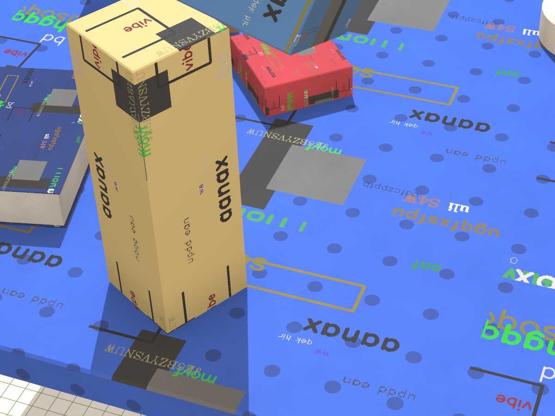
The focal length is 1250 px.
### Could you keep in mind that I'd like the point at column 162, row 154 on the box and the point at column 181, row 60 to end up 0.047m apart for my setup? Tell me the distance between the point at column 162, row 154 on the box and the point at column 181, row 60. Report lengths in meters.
0.06m

